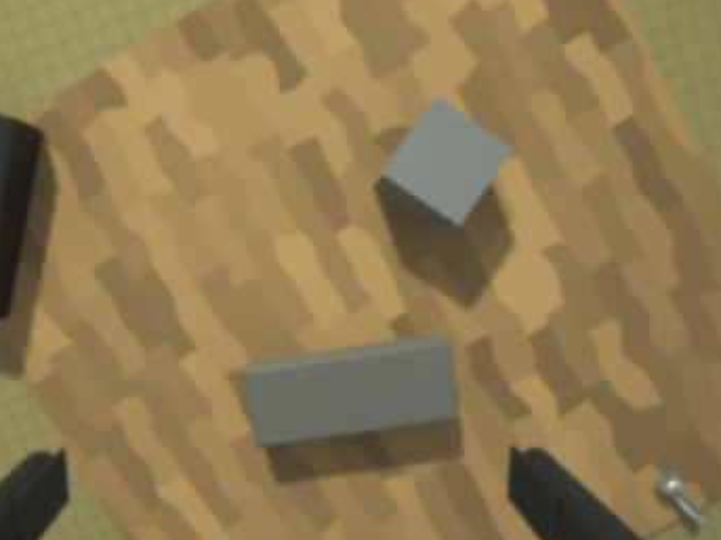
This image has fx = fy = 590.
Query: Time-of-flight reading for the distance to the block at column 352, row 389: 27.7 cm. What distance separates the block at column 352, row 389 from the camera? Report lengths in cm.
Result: It's 27.7 cm away.
